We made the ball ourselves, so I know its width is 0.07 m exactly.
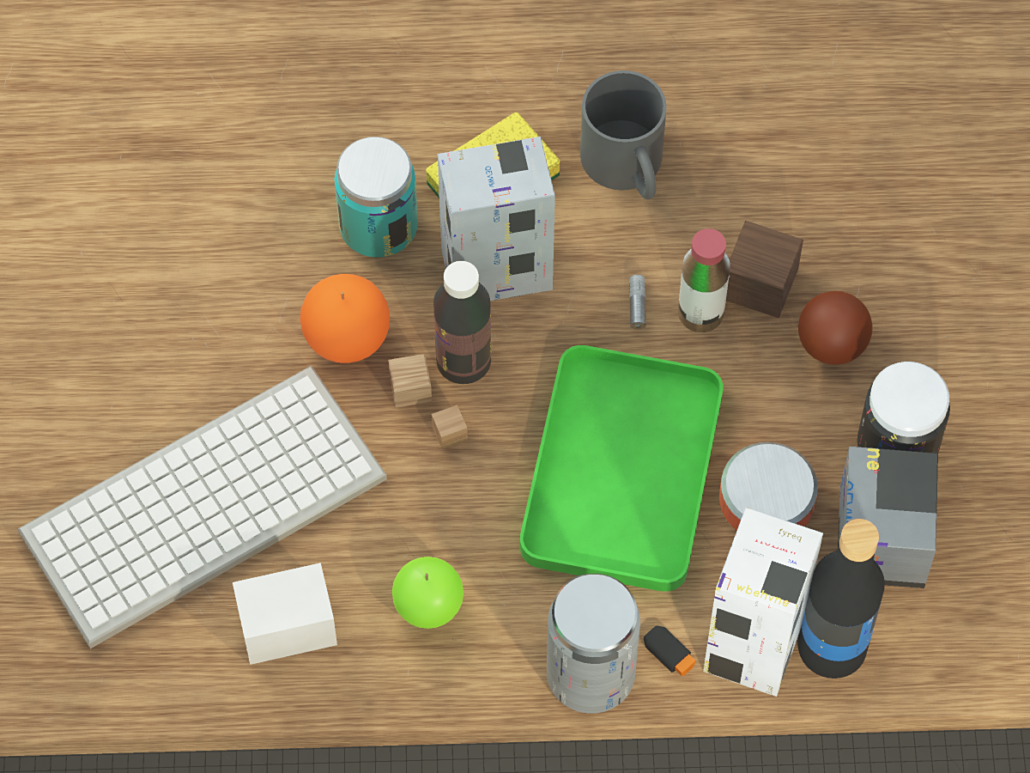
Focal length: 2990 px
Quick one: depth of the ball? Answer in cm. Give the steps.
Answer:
Actual span ~ 7.0 cm (from the question)
Edge pixels: (798, 328), (871, 328)
Span in pixels = 871 - 798 = 73 px
Distance = focal length * actual span / span in pixels = 2990 * 7.0 / 73 = 286.7 cm
